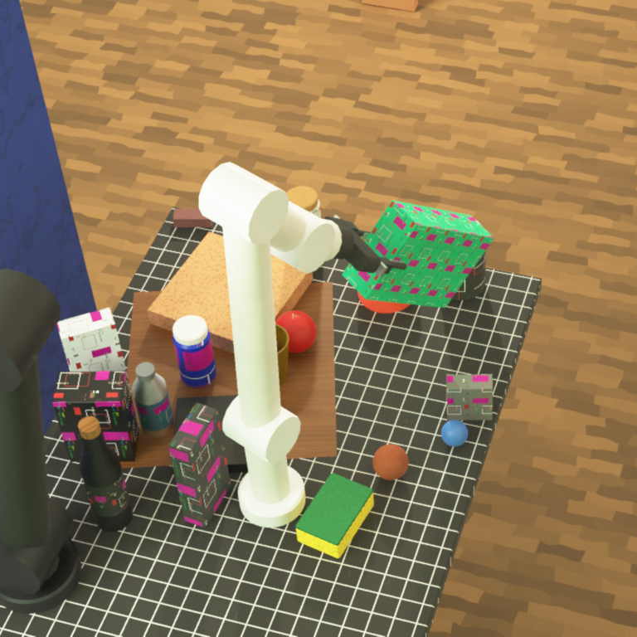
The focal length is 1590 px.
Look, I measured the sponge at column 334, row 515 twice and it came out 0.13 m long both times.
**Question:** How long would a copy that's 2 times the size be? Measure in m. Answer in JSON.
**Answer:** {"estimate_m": 0.26}

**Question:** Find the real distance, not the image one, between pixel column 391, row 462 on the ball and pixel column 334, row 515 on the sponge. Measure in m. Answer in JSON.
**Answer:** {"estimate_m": 0.13}

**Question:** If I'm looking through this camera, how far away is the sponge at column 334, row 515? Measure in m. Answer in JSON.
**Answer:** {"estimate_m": 2.6}

